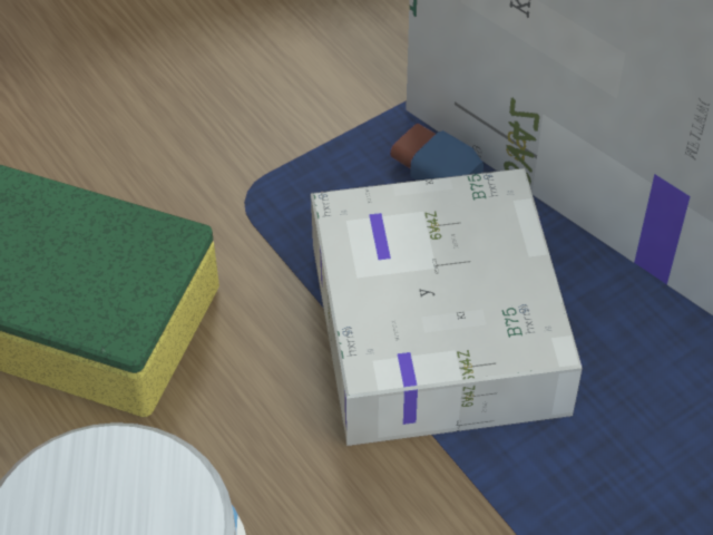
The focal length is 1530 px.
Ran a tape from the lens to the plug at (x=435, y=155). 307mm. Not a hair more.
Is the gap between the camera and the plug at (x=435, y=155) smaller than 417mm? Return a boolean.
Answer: true
